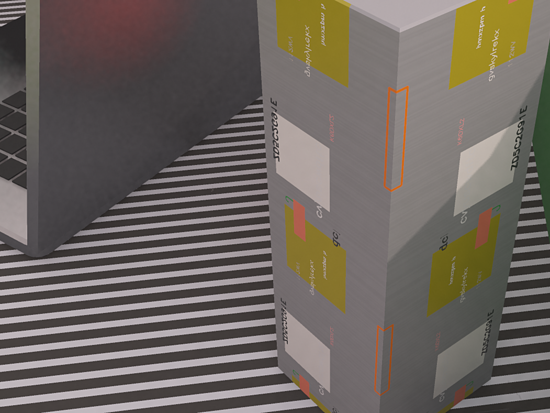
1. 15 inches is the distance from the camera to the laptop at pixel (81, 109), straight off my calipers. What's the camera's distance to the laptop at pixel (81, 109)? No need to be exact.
15 inches.
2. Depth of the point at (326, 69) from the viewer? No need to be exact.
Approx. 10 inches.
